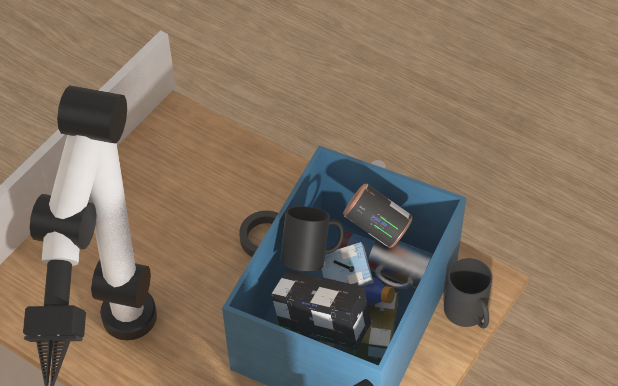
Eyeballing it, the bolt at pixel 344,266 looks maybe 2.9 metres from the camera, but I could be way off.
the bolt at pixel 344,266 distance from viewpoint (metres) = 2.3
